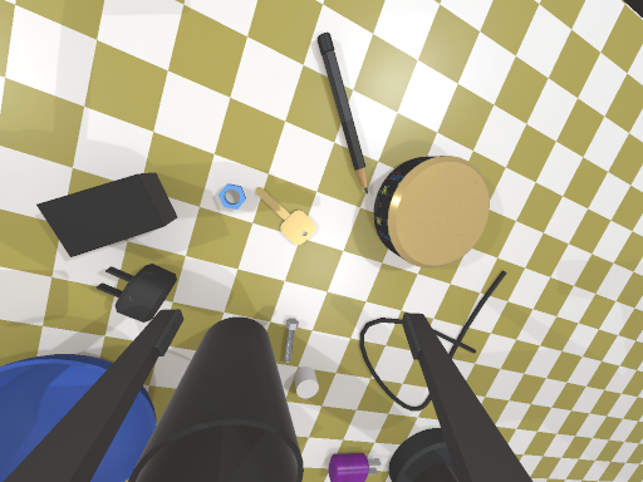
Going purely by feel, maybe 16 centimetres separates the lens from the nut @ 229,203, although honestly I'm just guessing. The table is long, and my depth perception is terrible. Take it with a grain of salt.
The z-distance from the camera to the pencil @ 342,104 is 19.1 centimetres.
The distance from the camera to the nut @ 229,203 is 19.2 centimetres.
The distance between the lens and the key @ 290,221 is 21.1 centimetres.
